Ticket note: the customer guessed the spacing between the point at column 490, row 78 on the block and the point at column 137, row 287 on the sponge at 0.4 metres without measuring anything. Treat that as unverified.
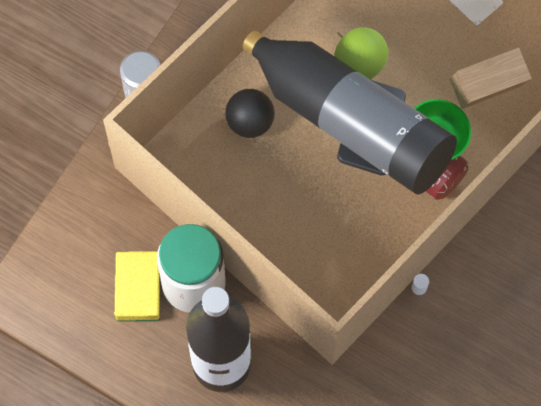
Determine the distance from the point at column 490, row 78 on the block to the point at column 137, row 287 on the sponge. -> about 0.53 metres
